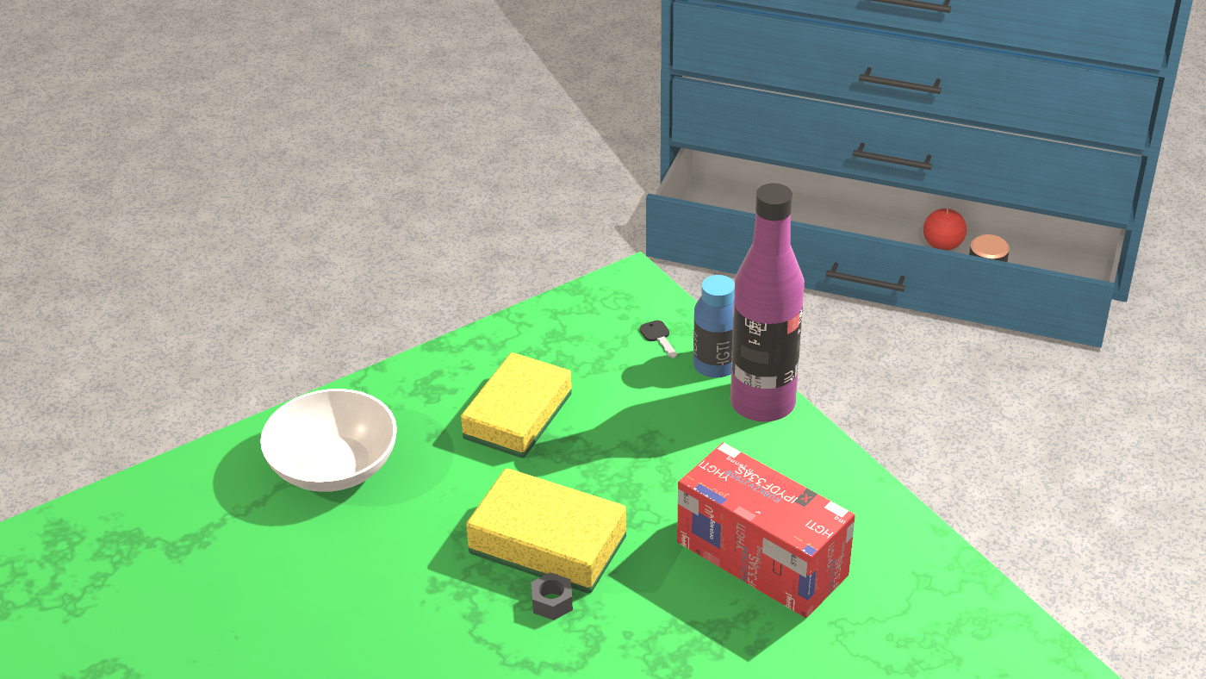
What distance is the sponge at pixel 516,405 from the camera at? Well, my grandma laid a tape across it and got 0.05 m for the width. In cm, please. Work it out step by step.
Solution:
True span = 5.0 cm (your figure)
Edges: (487, 382), (546, 426)
Span in pixels = √((546 − 487)² + (426 − 382)²) = 74 px
Focal length ≈ 1830 px
Distance from the camera = focal length × true span / span in pixels = 1830 × 5.0 / 74 = 123.6 cm
